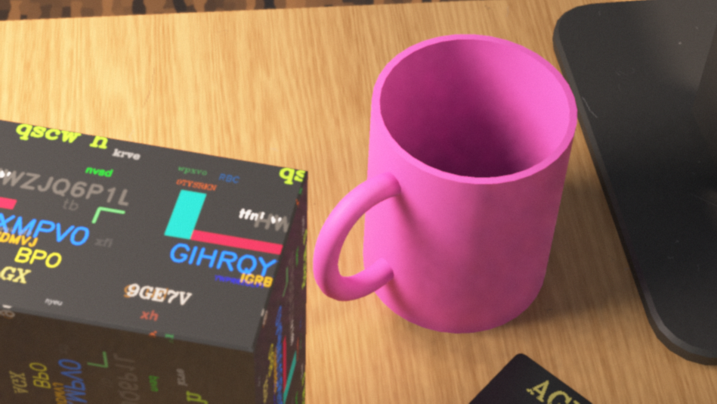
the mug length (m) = 0.125
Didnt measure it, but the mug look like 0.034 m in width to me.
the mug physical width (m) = 0.08
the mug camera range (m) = 0.546
